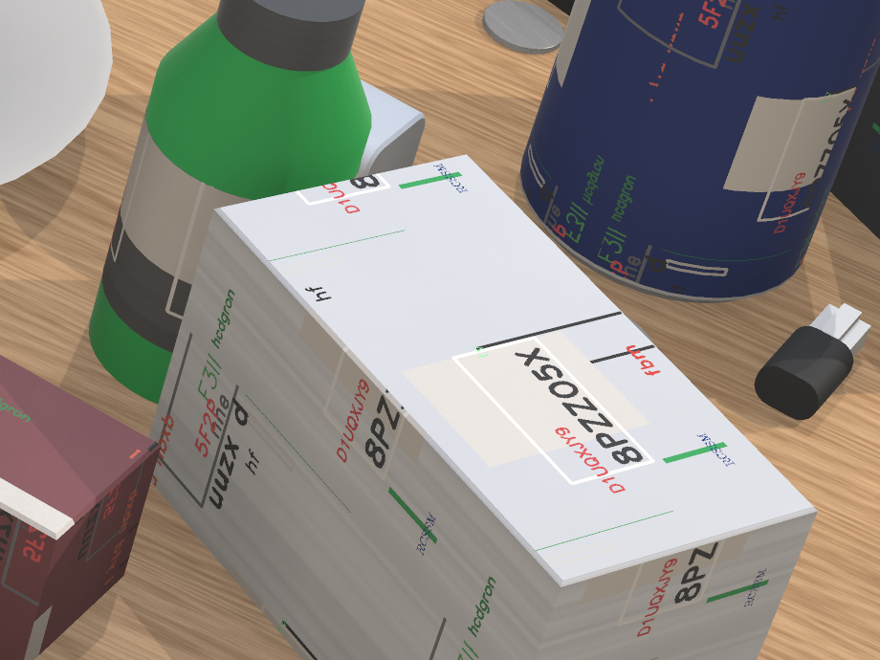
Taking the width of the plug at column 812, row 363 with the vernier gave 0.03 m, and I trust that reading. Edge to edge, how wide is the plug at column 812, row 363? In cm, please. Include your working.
Physical span: about 3.0 cm (your figure)
So the width is 3.0 cm.
